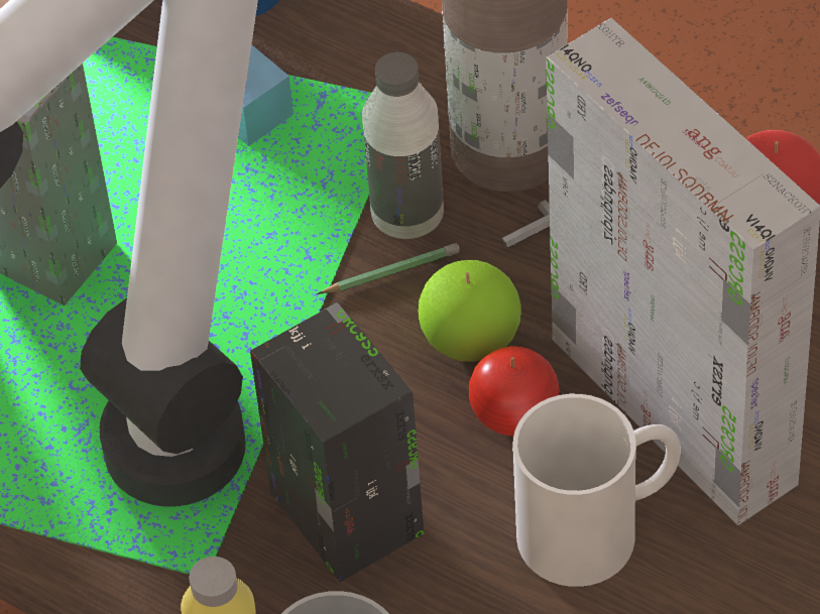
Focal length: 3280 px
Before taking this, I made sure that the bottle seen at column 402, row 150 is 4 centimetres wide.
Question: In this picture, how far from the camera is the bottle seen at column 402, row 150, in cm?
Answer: 178 centimetres.

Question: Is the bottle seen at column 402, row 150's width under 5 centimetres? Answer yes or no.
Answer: Yes.

